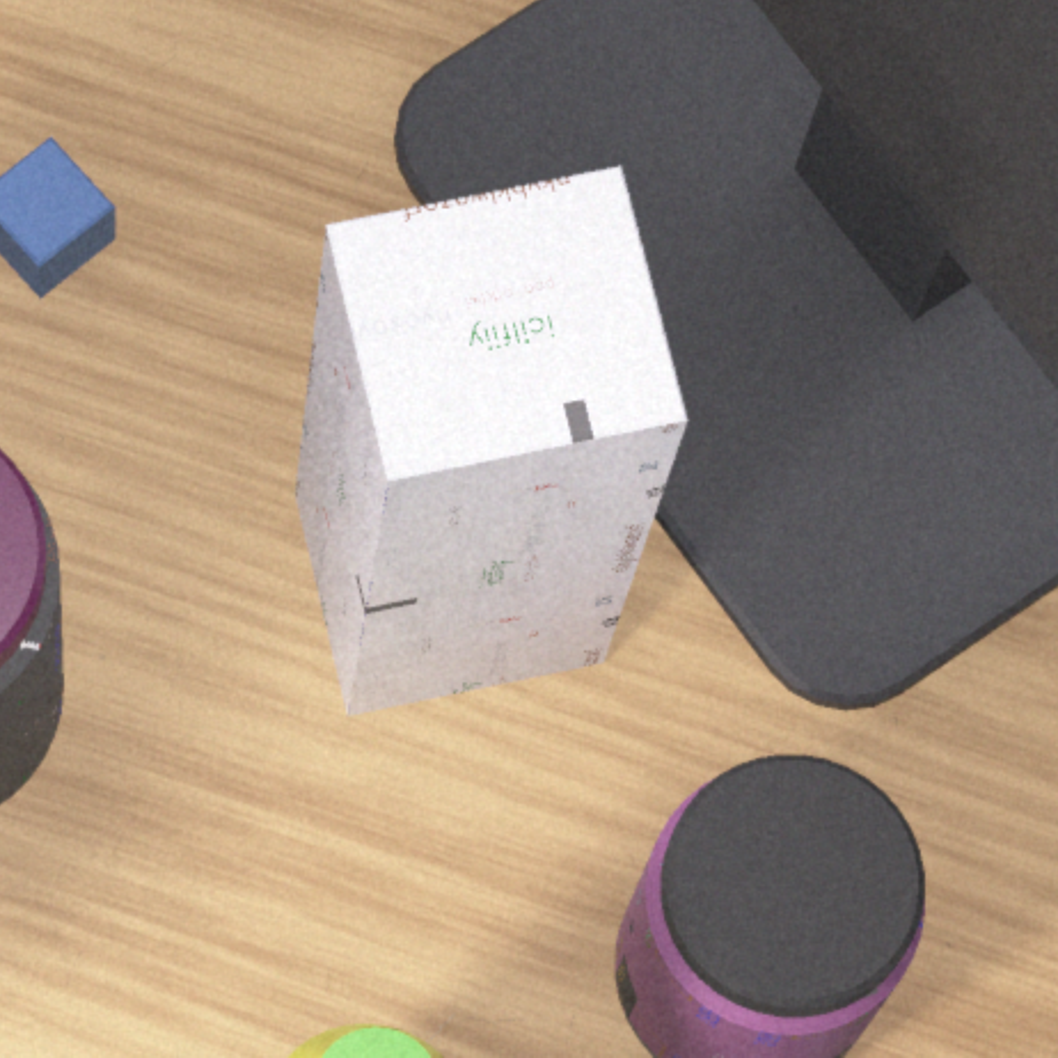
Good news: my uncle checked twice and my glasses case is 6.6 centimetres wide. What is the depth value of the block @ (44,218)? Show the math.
Real size: about 3.3 cm
Opposite edges: (1, 256), (88, 178)
Size in pixels = sqrt((88 - 1)^2 + (256 - 178)^2) = 117 px
Focal length: about 4980 px
Depth = focal length * real size / size in pixels = 4980 * 3.3 / 117 = 140.5 cm
